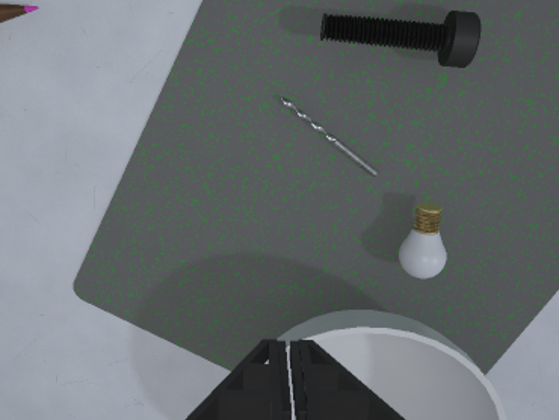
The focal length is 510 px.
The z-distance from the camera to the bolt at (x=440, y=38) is 216 mm.
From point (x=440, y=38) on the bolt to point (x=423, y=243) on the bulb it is 93 mm.
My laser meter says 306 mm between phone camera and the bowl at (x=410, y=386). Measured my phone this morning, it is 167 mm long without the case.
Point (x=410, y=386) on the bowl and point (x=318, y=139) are 156 mm apart.
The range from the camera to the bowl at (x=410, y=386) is 306 mm.
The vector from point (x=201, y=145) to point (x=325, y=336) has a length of 112 mm.
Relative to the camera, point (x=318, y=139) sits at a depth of 260 mm.
